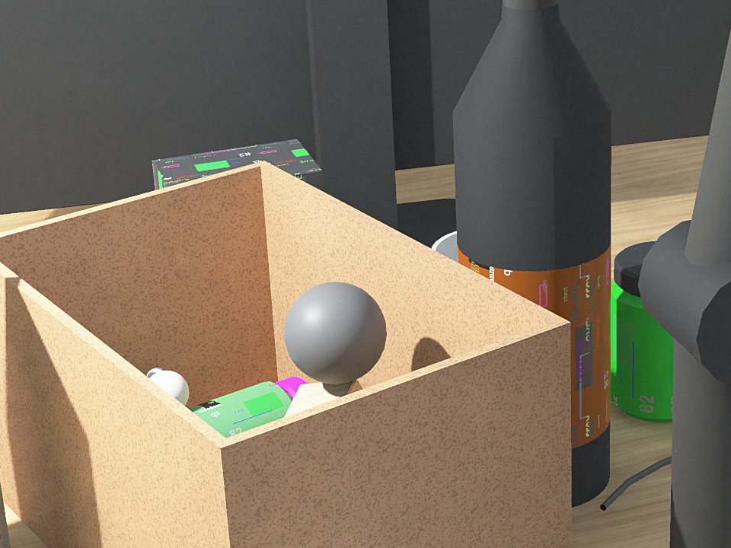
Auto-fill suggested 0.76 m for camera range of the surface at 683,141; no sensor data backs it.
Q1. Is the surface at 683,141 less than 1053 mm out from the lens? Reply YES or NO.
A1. NO

